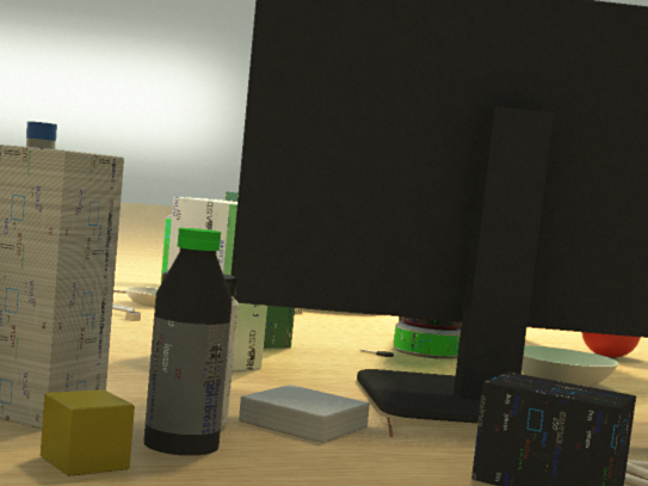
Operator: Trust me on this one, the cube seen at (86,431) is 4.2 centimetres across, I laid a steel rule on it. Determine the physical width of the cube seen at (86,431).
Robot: 4.2 centimetres
